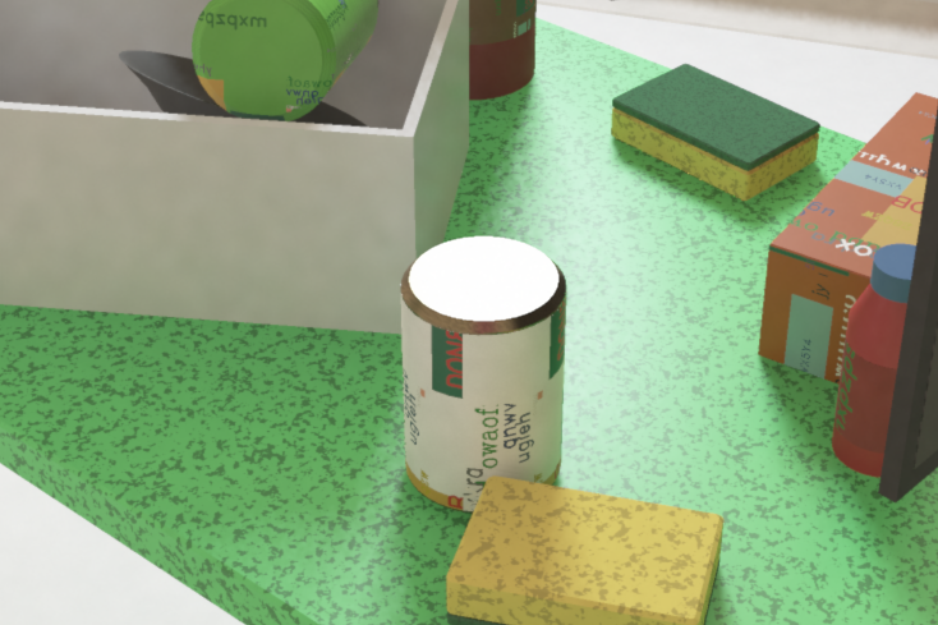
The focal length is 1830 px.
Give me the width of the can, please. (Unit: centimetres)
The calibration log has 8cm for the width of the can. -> 8cm
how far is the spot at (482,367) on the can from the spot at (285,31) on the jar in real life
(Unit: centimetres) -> 25cm
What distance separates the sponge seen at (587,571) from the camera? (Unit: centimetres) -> 87cm
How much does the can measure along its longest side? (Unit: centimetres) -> 13cm
